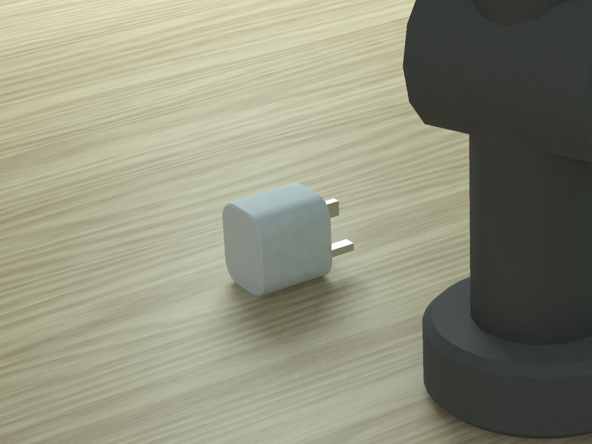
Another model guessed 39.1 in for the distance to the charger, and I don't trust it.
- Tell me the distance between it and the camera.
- approximately 34.7 in
